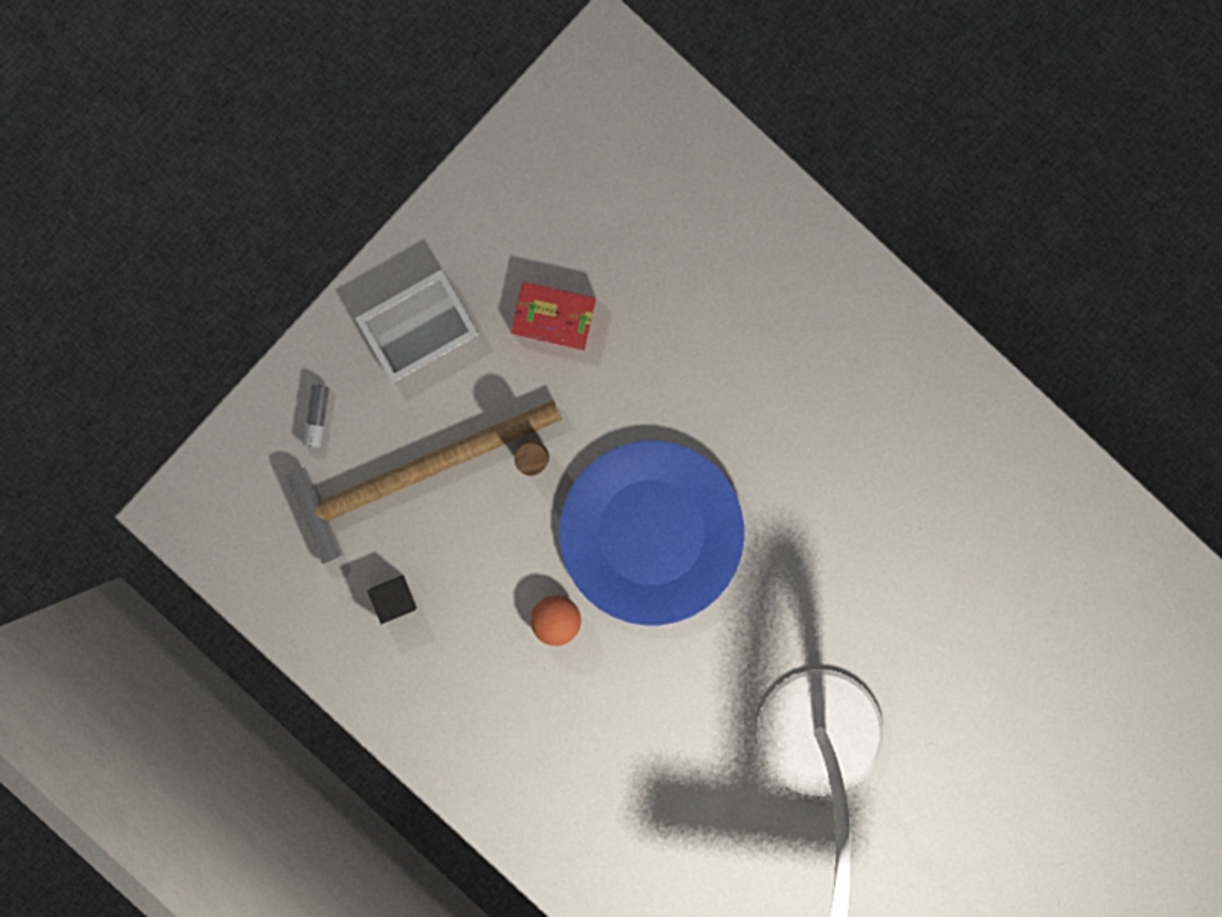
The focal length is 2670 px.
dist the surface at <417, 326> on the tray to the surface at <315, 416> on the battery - 0.16 m
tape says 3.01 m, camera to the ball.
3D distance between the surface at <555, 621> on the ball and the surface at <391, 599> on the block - 0.19 m
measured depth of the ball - 3.01 m
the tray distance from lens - 3.05 m
